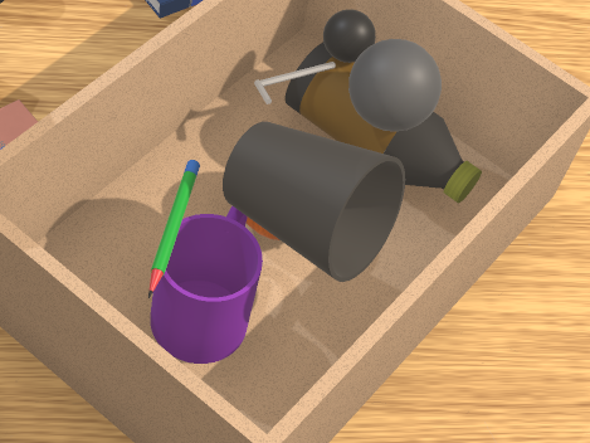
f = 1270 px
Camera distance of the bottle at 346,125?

962 mm

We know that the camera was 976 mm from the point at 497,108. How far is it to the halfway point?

488 mm

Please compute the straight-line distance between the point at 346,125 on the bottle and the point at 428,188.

85 mm

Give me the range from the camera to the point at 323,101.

965 mm

